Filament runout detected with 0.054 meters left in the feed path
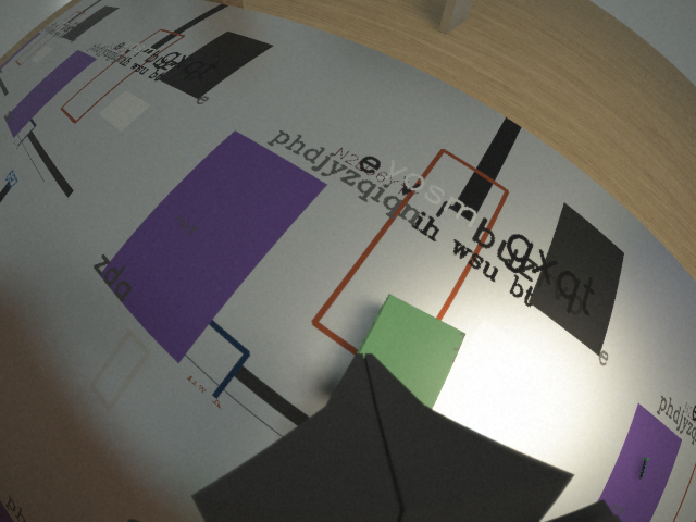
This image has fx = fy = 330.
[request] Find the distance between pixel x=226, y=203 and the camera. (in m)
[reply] about 0.215 meters
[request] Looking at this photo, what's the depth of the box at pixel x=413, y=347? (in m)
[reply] about 0.163 meters
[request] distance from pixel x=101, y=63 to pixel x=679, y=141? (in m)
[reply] about 2.816 meters
